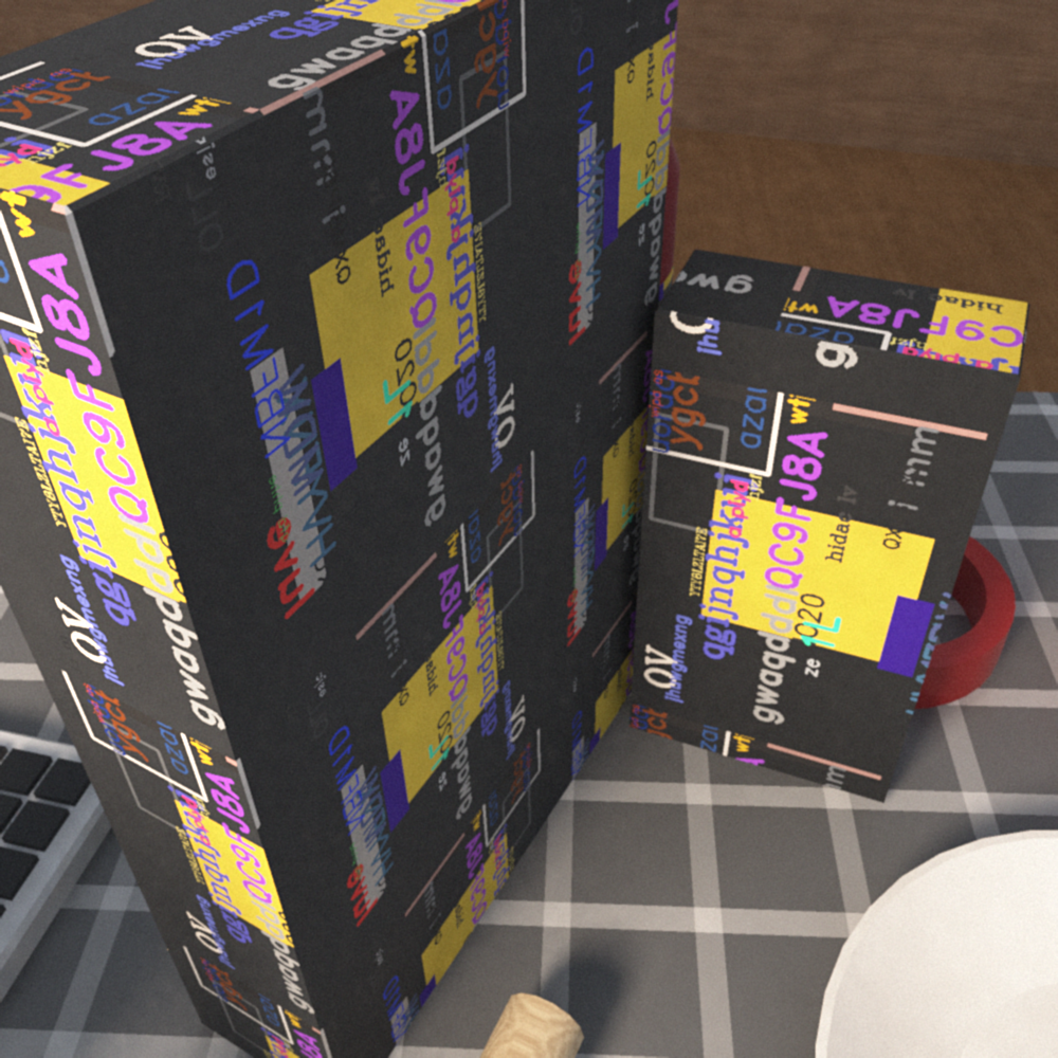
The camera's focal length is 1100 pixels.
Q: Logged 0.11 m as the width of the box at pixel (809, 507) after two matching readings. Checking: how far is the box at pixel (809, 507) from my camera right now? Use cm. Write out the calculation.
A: Real span ≈ 11.0 cm (your figure)
Opposite edges: (643, 502), (963, 554)
Span in pixels = √((963 - 643)² + (554 - 502)²) = 324 px
Distance = focal length × real span / span in pixels = 1100 × 11.0 / 324 = 37.3 cm
